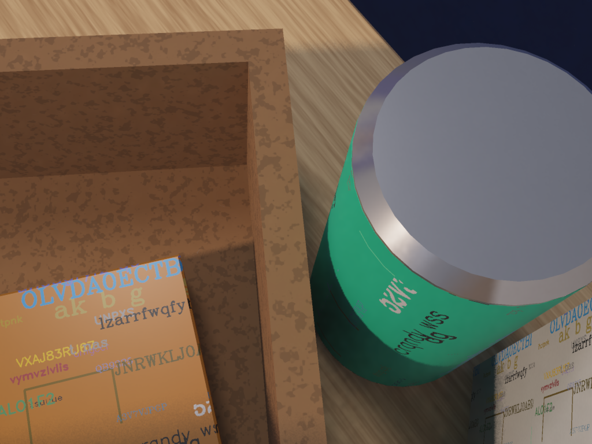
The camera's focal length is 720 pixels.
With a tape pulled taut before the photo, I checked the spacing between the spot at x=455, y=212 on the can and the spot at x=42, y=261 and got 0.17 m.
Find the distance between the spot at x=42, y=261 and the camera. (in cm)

26.5

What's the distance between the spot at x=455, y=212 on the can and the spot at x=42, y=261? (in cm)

17

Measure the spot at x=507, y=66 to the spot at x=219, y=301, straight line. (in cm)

14

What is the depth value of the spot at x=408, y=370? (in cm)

22.5

